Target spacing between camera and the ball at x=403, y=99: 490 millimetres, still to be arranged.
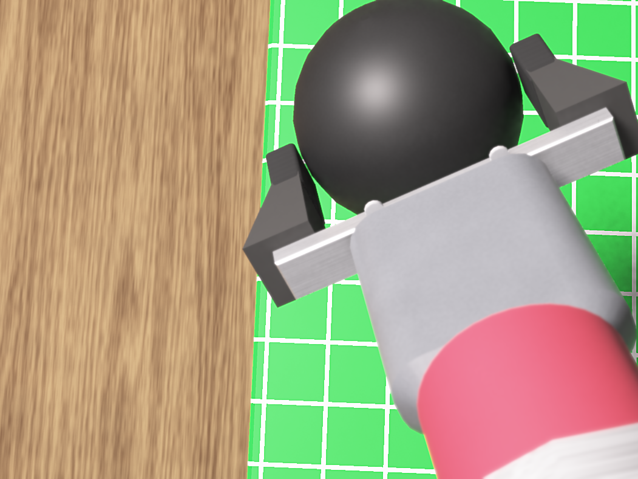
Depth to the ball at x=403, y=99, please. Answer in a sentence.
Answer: Relative to the camera, the ball at x=403, y=99 sits at a depth of 299 millimetres.
